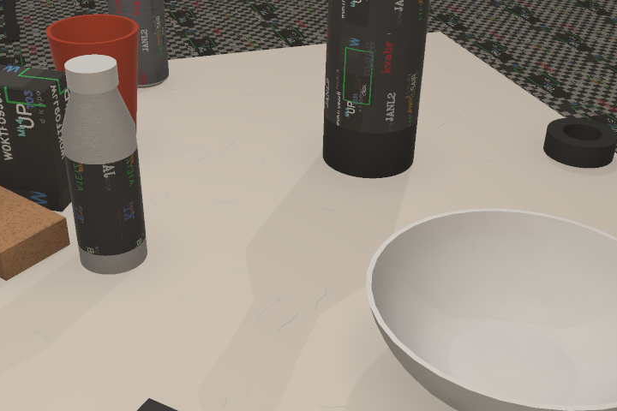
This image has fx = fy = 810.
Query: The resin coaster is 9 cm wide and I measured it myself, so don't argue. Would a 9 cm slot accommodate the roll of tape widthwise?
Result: yep
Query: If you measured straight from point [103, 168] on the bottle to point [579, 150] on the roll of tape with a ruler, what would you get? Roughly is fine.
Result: ~39 cm
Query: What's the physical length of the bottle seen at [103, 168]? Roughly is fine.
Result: ~14 cm
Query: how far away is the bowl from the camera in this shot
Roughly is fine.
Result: ~49 cm
